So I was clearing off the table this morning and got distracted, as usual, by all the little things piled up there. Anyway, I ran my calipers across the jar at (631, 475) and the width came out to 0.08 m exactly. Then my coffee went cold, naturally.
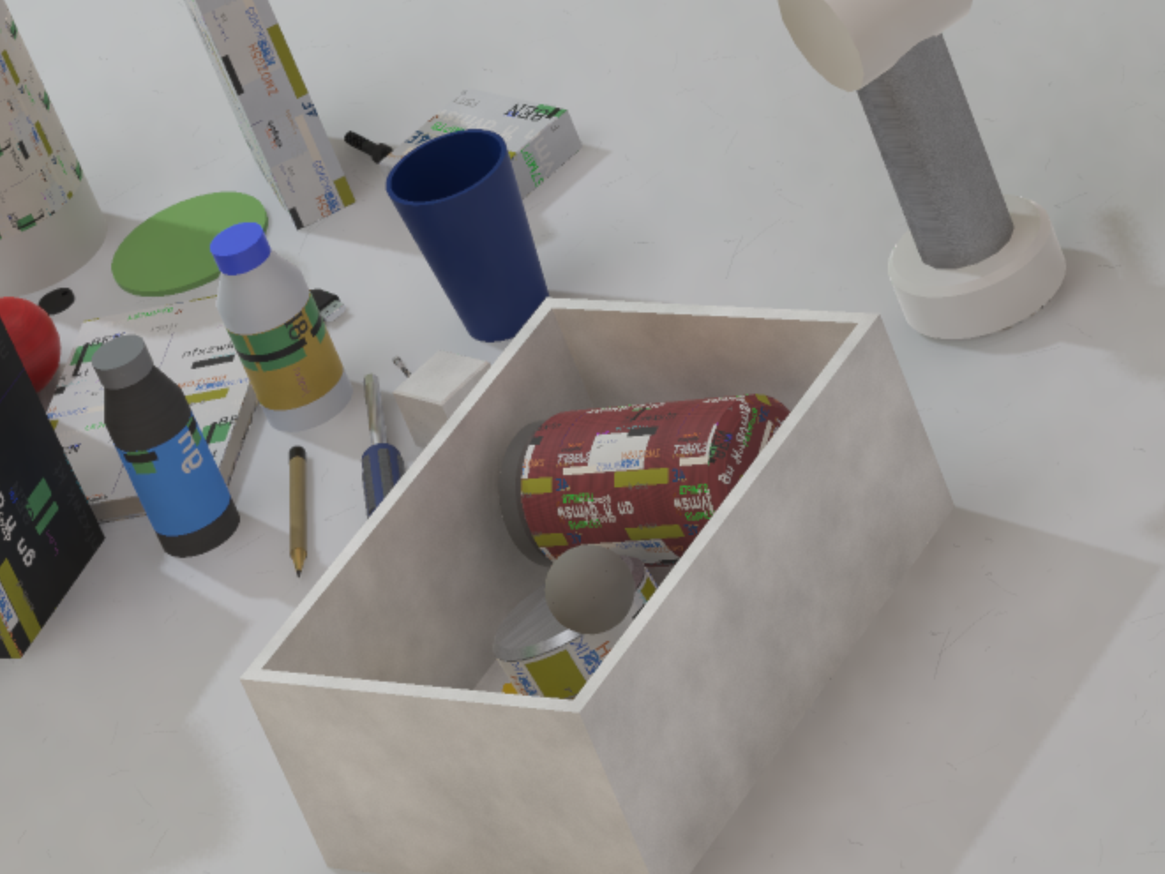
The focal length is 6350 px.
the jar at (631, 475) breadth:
0.08 m
